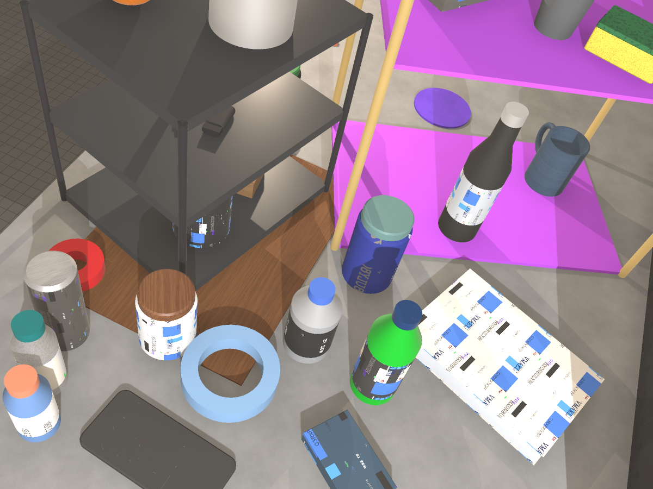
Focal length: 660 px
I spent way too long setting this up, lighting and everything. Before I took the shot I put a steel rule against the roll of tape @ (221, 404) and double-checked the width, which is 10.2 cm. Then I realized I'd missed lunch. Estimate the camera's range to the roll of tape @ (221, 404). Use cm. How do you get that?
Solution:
Real size: about 10.2 cm, as given
Edges: (180, 373), (279, 373)
Size in the image = 279 - 180 = 99 px
Distance = focal length * real size / size in the image = 660 * 10.2 / 99 = 68.0 cm
